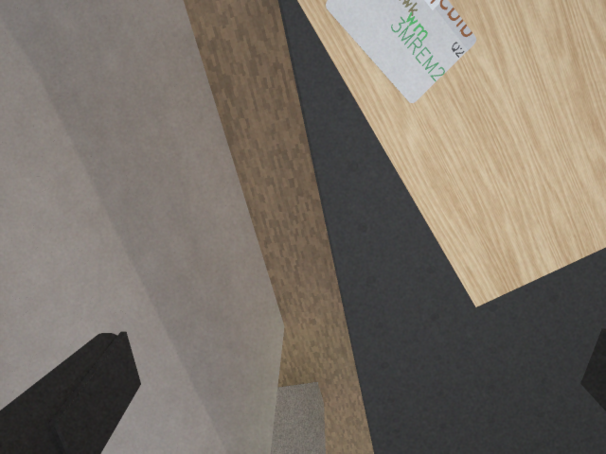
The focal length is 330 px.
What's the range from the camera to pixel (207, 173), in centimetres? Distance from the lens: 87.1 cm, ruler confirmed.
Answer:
87.1 centimeters
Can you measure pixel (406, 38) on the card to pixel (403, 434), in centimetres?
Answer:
39.6 centimeters
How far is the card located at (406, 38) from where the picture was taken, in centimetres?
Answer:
21.4 centimeters
